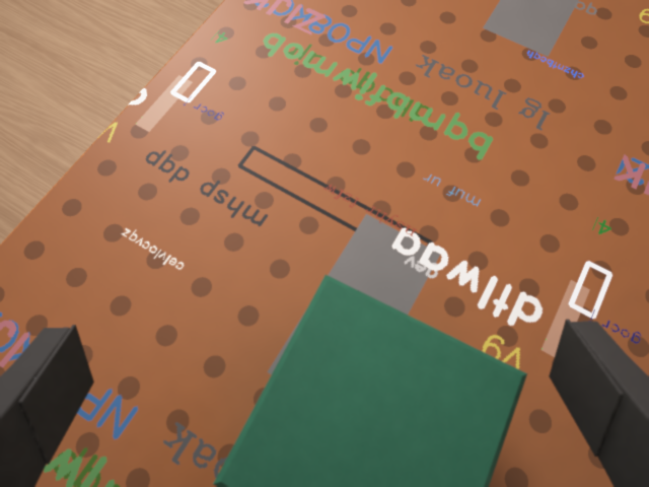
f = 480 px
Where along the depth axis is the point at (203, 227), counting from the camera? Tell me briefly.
The z-distance from the camera to the point at (203, 227) is 163 mm.
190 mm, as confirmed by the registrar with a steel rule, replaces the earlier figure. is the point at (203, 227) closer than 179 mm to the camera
No.
